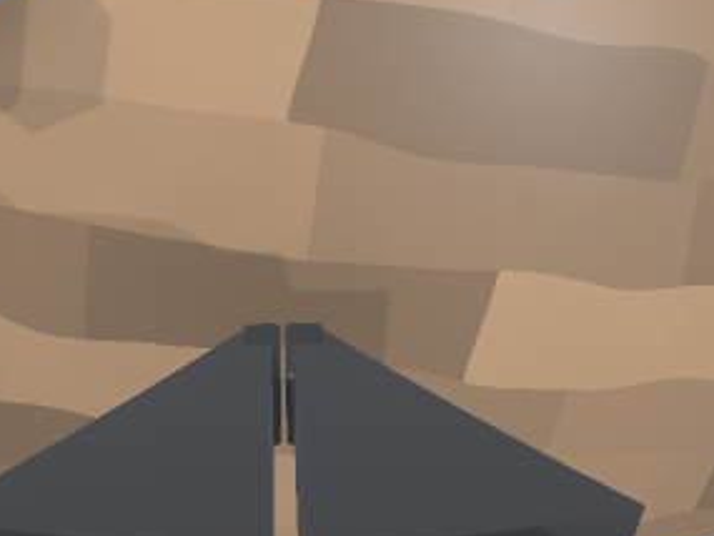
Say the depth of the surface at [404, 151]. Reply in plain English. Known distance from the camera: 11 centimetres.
11 centimetres from the camera.

